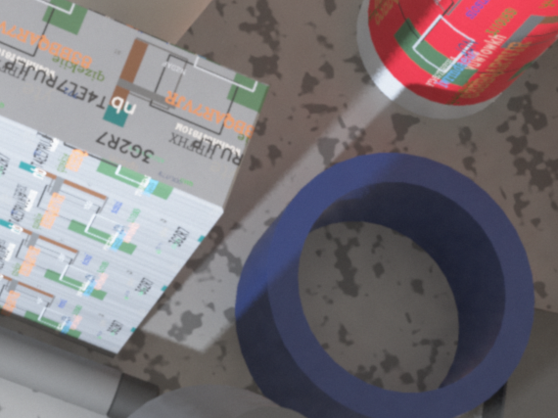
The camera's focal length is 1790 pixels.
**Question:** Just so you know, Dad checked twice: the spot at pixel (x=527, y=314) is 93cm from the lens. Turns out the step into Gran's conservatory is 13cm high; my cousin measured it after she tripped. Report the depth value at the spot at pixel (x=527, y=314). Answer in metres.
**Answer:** 0.93

